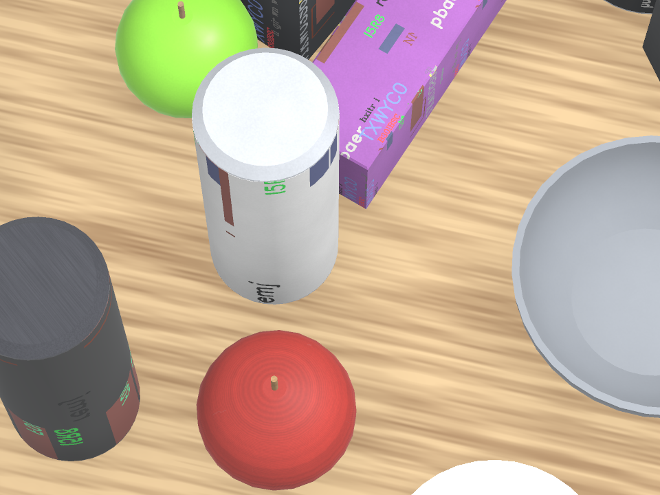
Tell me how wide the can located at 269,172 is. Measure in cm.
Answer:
approximately 5.2 cm
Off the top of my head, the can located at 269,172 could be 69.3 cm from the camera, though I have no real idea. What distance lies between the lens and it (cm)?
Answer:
approximately 73.8 cm
